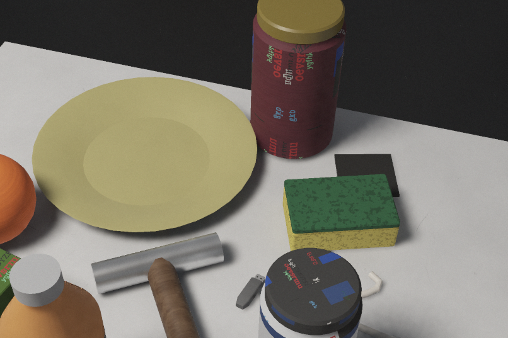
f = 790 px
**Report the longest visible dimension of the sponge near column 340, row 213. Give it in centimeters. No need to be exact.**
10

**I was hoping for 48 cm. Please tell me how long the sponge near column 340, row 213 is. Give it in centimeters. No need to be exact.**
10

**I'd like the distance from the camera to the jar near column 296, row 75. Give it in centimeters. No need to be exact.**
70

